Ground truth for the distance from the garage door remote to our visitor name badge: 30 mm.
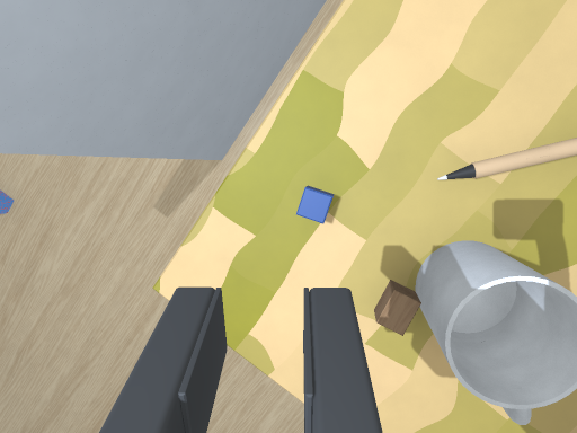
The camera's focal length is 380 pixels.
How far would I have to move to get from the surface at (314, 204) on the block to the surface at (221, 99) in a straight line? 685 mm.
